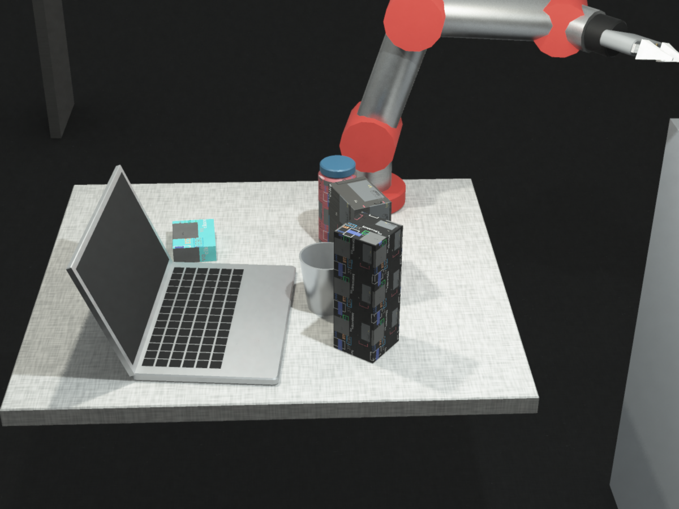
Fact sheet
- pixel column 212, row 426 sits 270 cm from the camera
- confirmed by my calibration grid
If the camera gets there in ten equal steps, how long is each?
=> 27 cm
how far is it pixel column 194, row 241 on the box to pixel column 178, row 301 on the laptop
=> 15 cm
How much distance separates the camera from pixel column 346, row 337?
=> 163 cm
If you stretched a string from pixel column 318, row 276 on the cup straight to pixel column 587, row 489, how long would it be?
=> 112 cm
